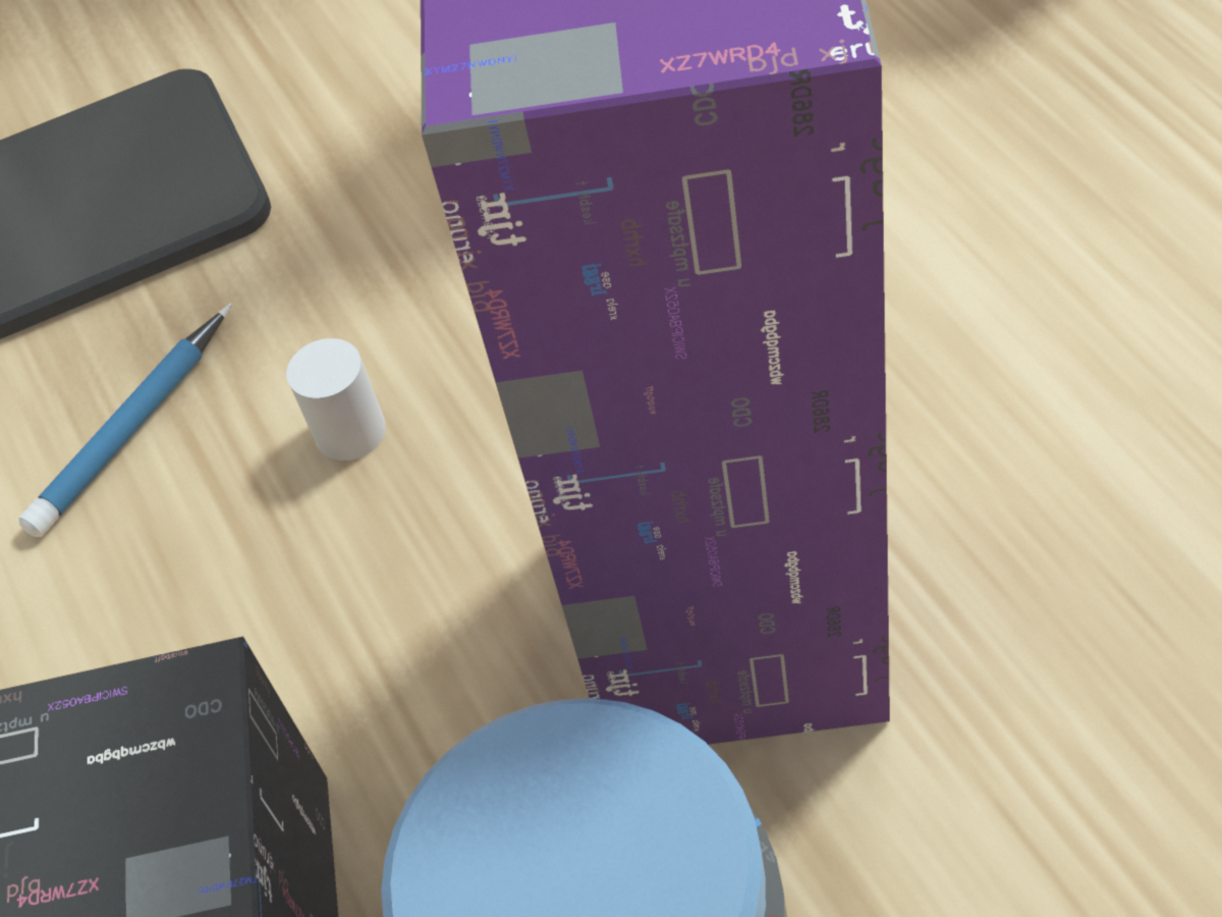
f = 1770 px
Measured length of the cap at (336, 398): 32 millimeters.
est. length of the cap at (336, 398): 32 millimeters
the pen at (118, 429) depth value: 471 millimeters
